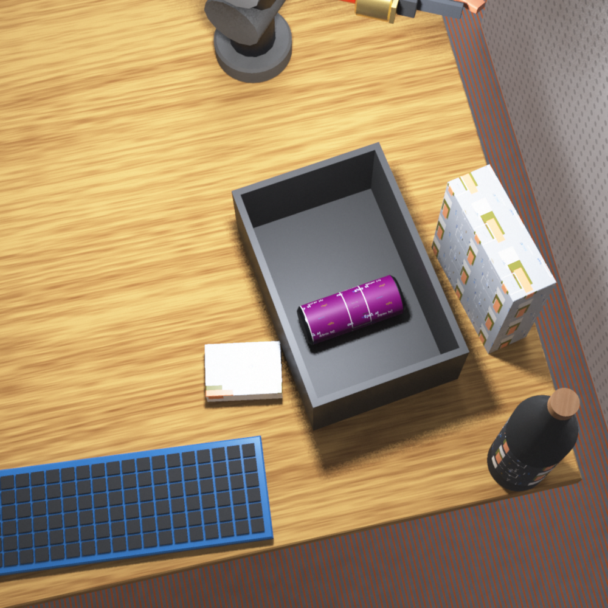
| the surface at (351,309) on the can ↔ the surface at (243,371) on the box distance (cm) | 16 |
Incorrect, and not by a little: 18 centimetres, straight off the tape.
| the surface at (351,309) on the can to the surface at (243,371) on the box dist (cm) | 18 |
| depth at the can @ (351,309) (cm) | 169 |
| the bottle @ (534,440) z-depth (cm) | 144 |
